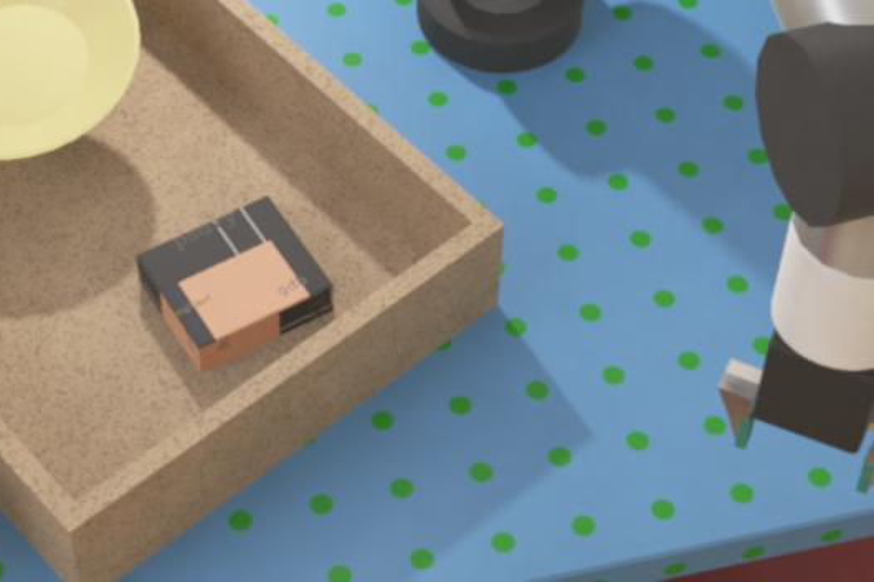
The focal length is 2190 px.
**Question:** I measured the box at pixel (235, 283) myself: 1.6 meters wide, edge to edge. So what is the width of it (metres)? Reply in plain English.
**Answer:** It looks closer to 0.09 meters, so I'd double-check that 1.6 meters.

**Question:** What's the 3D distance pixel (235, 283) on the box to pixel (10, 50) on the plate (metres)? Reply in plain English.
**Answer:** Roughly 0.21 meters in a straight line.

